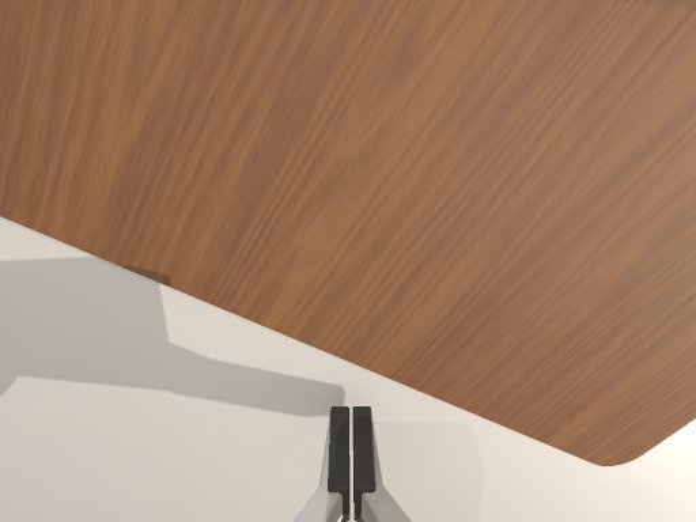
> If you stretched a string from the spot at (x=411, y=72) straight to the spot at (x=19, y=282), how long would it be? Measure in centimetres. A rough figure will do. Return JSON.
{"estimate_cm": 10}
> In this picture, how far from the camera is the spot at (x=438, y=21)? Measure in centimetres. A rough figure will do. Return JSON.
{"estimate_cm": 8}
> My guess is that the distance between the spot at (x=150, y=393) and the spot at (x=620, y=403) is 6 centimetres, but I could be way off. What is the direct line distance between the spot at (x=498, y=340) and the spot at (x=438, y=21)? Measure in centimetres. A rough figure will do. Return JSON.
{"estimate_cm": 8}
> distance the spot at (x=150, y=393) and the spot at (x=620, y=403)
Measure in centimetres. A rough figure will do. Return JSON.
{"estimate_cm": 14}
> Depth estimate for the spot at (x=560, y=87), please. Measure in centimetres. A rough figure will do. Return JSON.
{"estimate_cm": 9}
